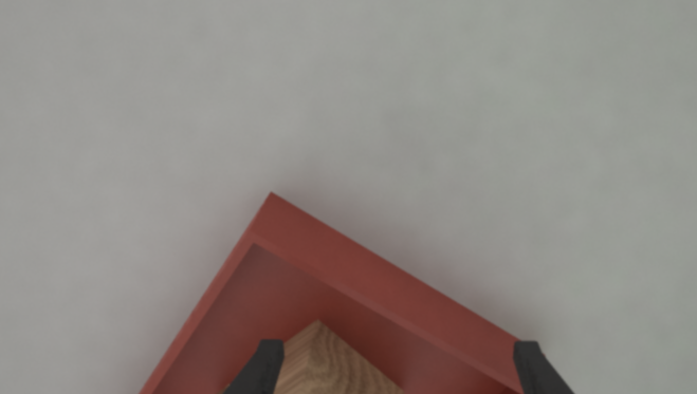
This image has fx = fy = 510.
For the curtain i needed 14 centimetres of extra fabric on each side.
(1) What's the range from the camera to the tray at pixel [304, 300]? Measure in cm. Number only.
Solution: 18.3
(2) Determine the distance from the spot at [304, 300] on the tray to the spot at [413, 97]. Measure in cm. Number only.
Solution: 8.2
